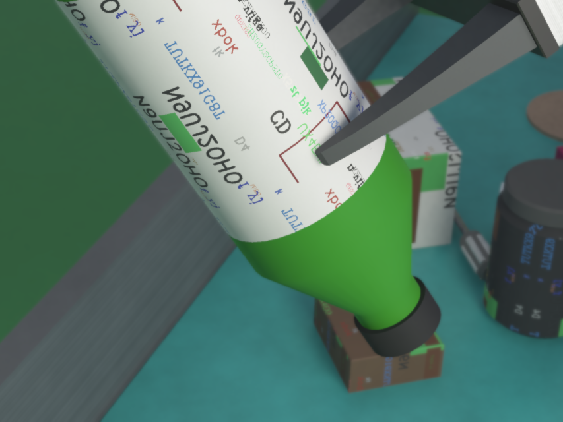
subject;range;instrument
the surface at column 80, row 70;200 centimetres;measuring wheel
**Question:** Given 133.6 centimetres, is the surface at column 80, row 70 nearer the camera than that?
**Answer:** no

